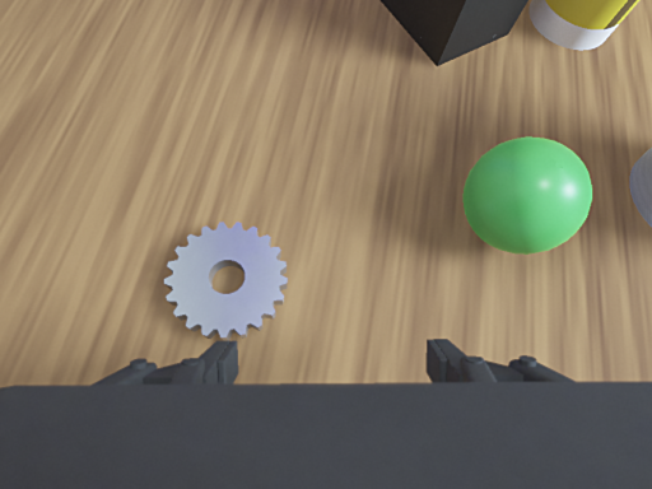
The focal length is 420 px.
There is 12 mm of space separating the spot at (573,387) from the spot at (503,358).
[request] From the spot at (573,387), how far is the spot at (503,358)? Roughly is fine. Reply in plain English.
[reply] Roughly 12 centimeters. The 12 mm figure must have the wrong number or unit.
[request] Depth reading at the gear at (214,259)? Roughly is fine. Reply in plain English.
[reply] I'd estimate 18 centimeters.
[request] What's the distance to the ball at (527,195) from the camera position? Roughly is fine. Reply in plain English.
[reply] That's 16 centimeters.
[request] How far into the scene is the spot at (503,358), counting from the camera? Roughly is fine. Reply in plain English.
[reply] Around 19 centimeters.
